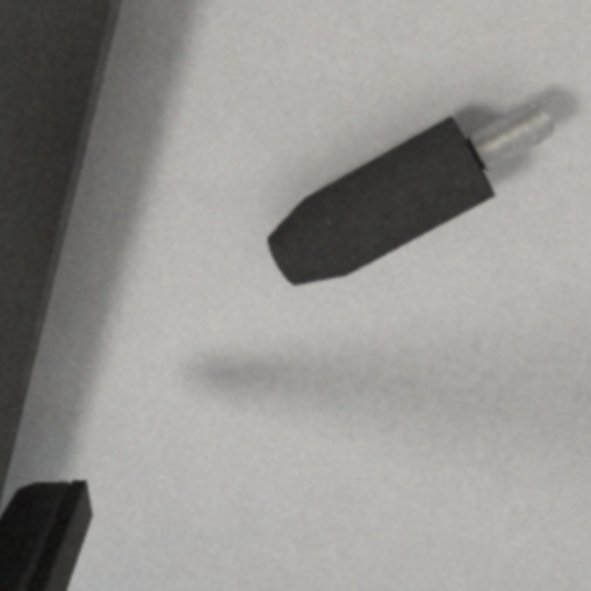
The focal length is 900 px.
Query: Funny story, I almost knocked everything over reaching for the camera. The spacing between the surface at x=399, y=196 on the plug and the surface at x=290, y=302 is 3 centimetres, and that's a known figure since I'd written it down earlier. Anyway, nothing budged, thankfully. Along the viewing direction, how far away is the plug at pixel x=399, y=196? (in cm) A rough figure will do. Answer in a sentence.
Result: The z-distance from the camera to the plug at pixel x=399, y=196 is 11 centimetres.
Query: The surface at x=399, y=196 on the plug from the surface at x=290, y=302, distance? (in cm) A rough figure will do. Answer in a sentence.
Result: As the crow flies, the surface at x=399, y=196 on the plug to the surface at x=290, y=302 is 3 centimetres.
